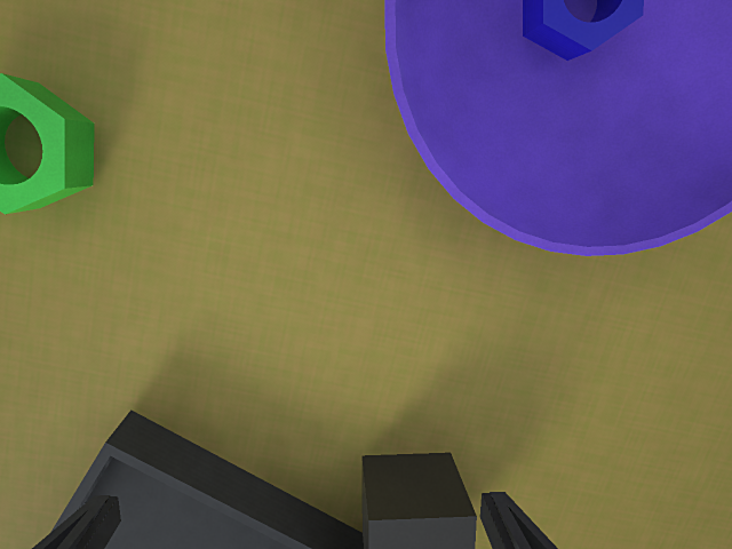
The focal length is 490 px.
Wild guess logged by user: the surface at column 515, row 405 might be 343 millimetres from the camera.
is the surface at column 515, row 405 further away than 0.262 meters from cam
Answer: No
